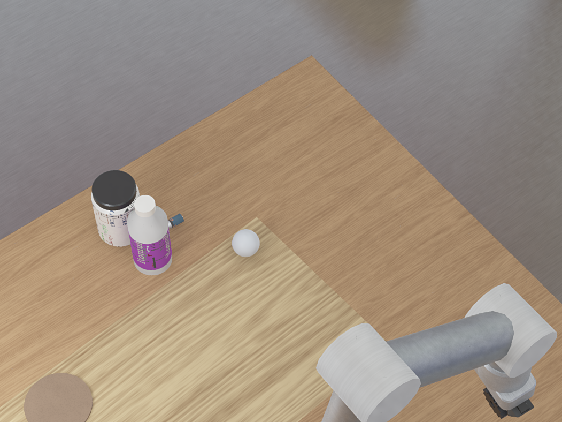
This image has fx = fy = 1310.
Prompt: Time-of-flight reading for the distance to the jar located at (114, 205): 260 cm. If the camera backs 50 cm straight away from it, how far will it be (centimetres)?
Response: That would be 310 cm.

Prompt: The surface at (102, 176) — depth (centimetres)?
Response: The surface at (102, 176) sits 264 cm from the camera.

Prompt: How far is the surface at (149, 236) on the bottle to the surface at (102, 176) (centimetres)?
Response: The 3D distance between the surface at (149, 236) on the bottle and the surface at (102, 176) comes to 17 cm.

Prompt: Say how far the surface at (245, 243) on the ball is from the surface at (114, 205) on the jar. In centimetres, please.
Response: The 3D distance between the surface at (245, 243) on the ball and the surface at (114, 205) on the jar comes to 28 cm.

